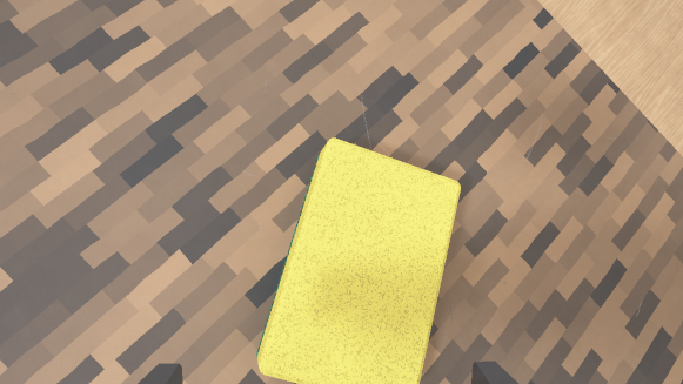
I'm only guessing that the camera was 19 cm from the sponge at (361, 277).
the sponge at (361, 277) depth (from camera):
17 cm
